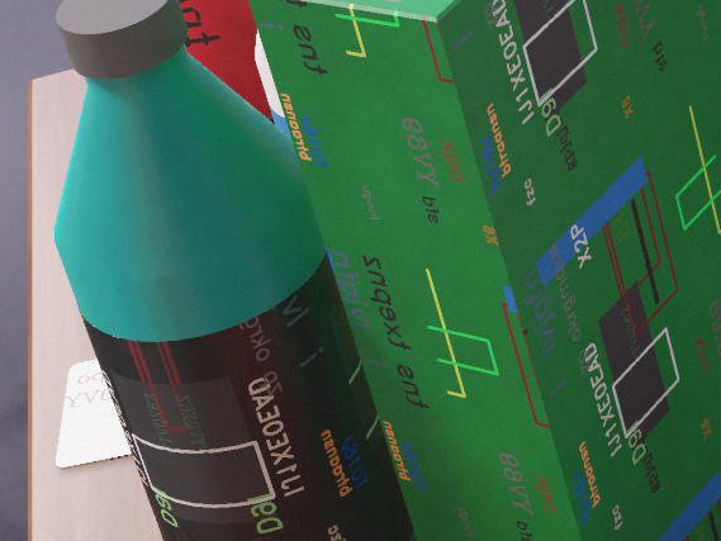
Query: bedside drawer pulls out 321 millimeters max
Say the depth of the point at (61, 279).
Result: Roughly 1101 millimeters
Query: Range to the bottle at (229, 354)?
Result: Roughly 840 millimeters
